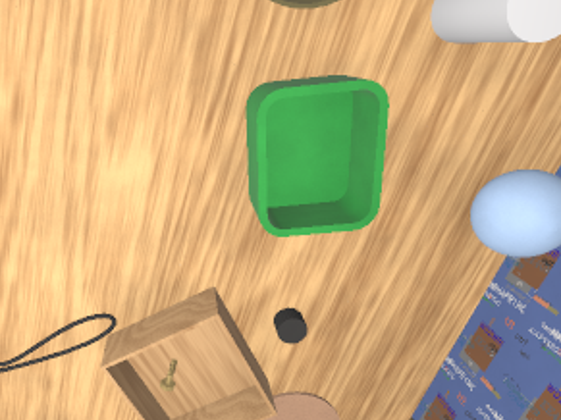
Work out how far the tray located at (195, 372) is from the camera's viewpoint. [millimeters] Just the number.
431
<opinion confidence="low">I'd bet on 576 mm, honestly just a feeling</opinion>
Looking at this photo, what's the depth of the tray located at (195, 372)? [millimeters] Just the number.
431
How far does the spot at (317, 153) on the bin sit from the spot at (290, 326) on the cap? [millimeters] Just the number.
152
